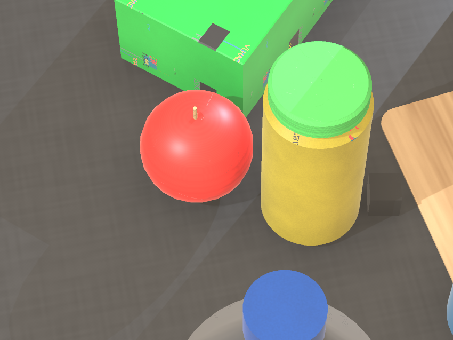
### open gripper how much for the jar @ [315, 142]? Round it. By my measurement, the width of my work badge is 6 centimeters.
Approx. 6 centimeters.

